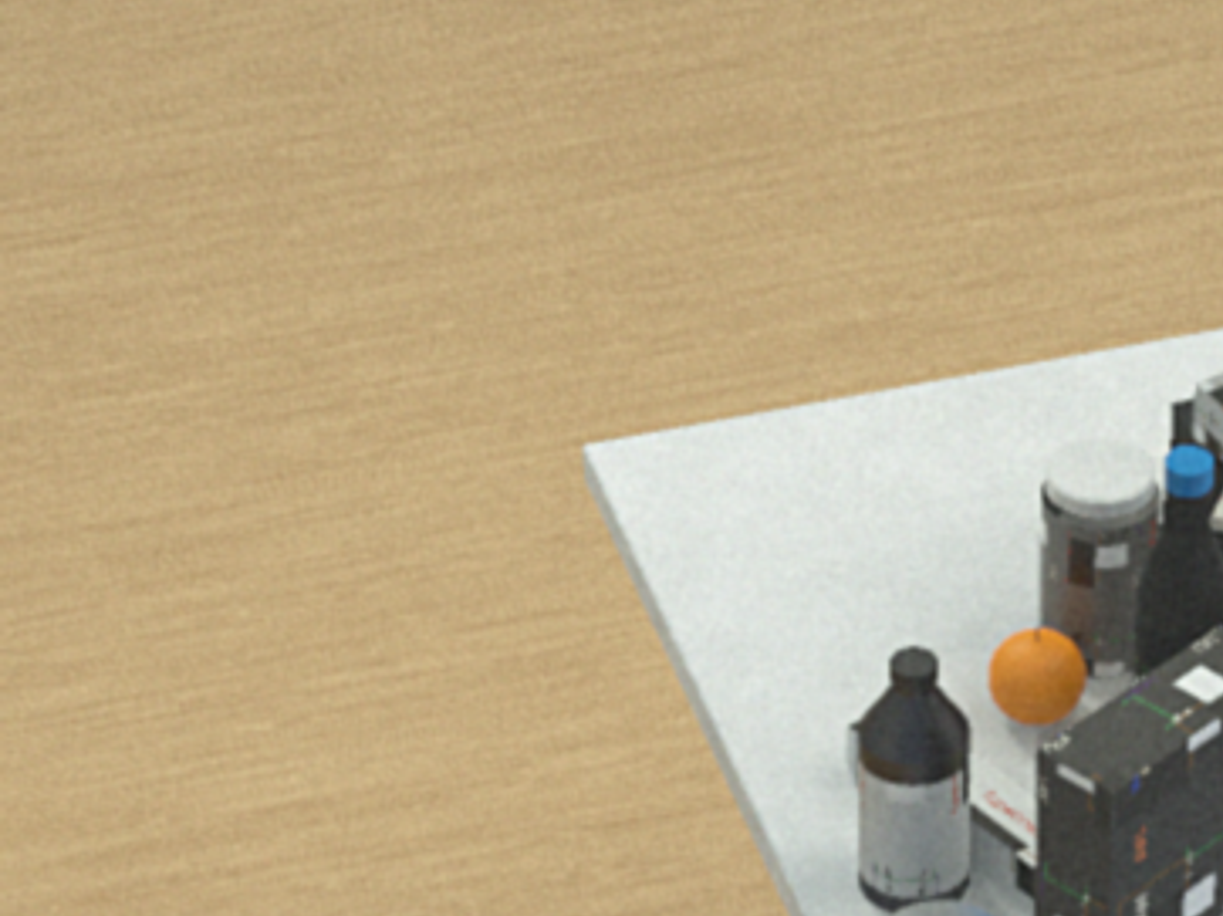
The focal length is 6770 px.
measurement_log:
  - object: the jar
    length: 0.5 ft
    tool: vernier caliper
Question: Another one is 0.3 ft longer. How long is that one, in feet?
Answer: 0.8 ft

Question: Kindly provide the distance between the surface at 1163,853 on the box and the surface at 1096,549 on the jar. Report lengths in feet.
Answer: approximately 1.2 ft

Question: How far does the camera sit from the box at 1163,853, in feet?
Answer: approximately 12.7 ft

